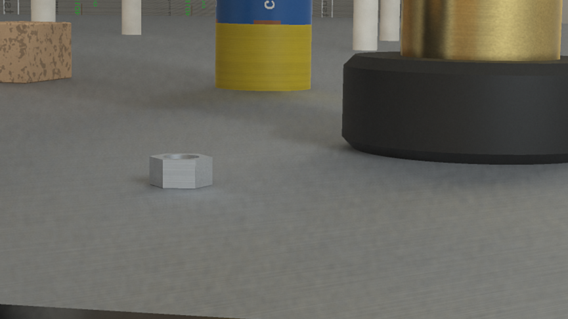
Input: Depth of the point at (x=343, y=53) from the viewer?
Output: 134.8 centimetres
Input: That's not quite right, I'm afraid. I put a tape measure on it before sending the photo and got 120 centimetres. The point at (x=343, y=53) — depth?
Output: 120 centimetres
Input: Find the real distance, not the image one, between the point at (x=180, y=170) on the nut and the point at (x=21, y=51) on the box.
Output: 40.2 centimetres
